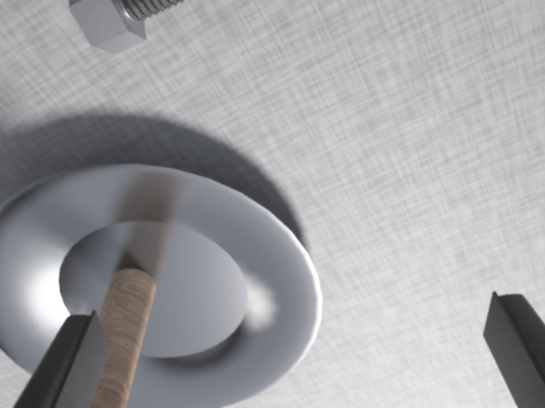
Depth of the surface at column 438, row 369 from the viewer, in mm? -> 314 millimetres.
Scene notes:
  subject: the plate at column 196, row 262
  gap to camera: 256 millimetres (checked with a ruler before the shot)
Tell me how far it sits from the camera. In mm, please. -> 256 millimetres.
